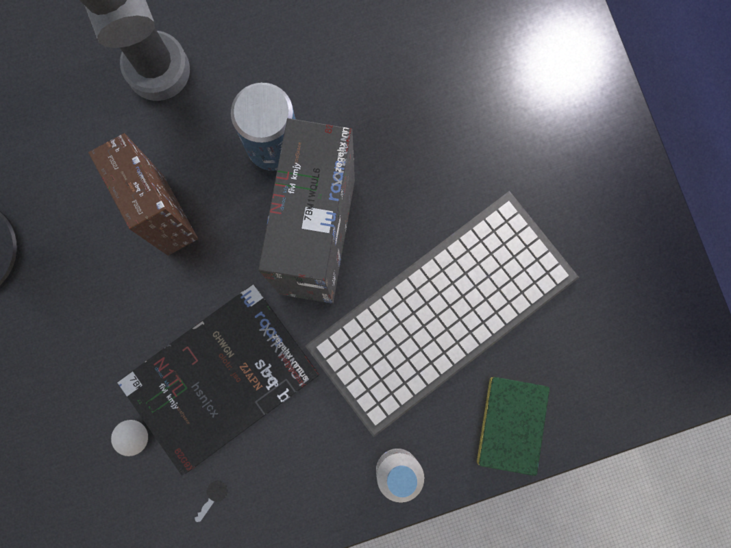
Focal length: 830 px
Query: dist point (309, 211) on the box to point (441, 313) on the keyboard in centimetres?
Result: 24.6 cm.
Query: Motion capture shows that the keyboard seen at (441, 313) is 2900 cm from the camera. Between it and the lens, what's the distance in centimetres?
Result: About 95.8 cm, going by the photo. Is 2900 cm a typo?
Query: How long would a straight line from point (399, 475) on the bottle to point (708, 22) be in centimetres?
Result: 63.4 cm.
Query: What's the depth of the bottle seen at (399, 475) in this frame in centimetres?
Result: 82.8 cm.
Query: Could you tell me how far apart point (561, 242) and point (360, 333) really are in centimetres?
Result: 26.2 cm.
